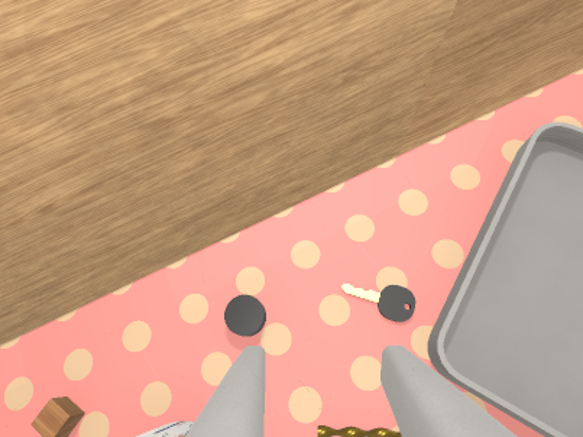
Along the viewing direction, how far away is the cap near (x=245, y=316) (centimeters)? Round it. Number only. 23
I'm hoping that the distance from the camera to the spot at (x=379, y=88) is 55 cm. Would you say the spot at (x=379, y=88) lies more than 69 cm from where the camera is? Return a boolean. True
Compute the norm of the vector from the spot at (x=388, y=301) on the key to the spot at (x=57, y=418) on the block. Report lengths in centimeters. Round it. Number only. 21
